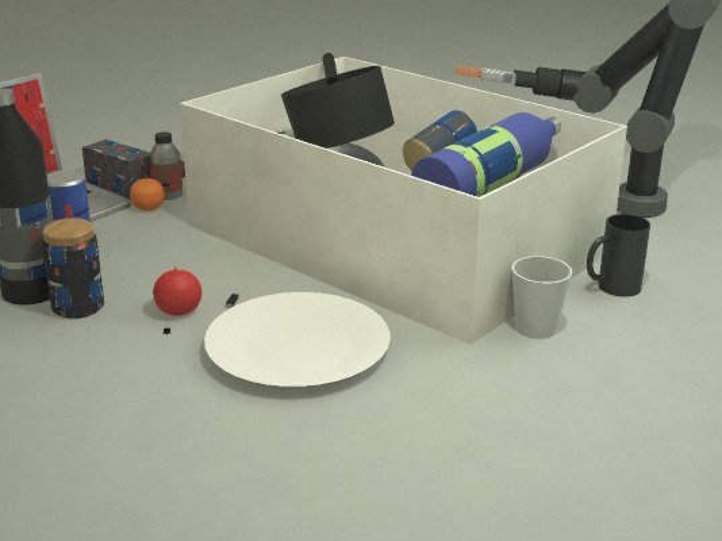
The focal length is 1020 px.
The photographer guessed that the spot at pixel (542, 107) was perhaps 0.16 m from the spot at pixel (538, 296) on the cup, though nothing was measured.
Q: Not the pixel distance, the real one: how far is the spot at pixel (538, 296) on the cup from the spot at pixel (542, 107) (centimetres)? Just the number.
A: 42.1
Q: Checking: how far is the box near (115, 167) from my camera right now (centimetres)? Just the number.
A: 186.9
